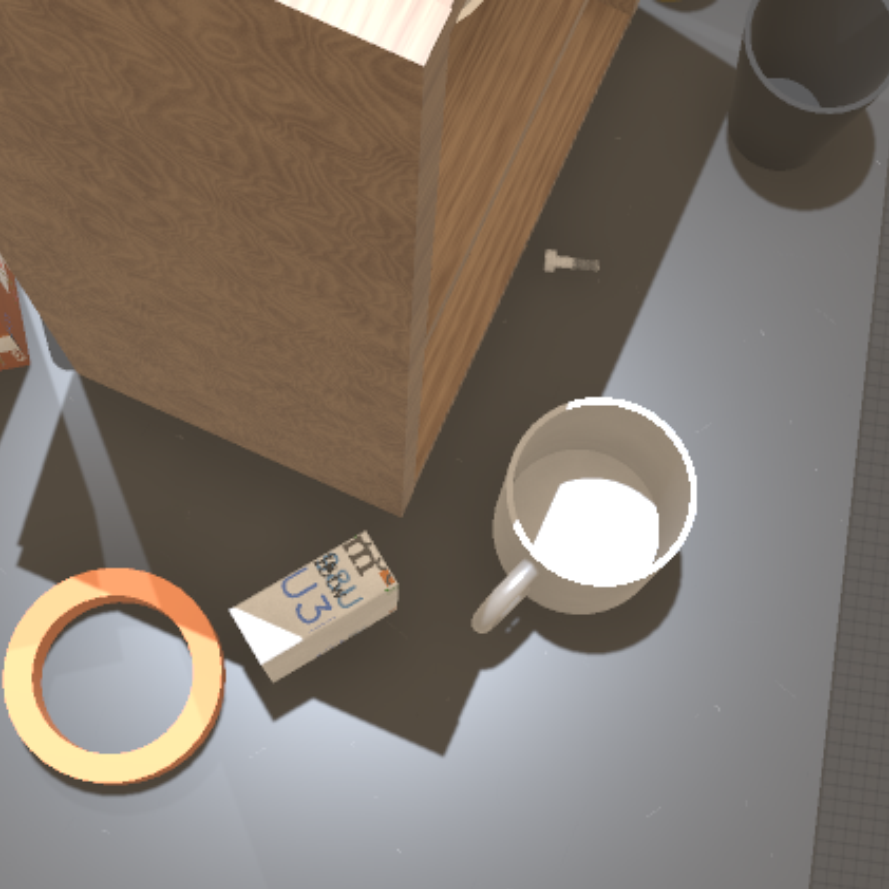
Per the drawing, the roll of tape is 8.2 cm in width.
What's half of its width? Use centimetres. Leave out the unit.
4.1
